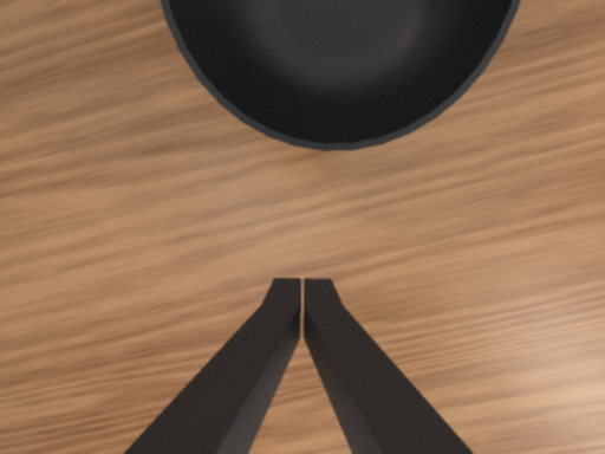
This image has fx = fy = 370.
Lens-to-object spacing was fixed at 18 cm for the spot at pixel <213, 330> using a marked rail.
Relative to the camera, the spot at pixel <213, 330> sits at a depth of 18 cm.
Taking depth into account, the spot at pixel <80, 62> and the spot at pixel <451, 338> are 20 cm apart.
